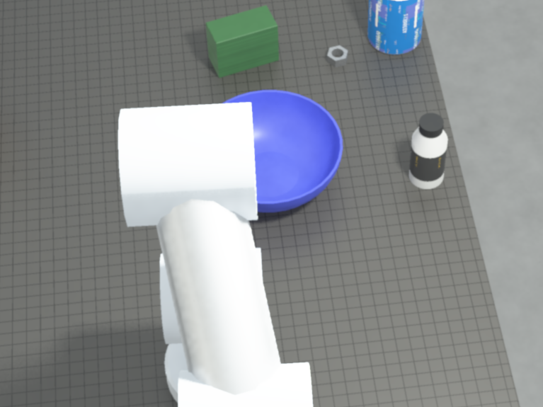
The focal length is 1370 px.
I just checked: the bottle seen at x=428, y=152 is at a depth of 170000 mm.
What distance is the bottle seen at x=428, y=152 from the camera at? Roughly 1679 mm. The 170000 mm figure must have the wrong number or unit.
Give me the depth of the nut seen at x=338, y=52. Depth: 1878 mm.
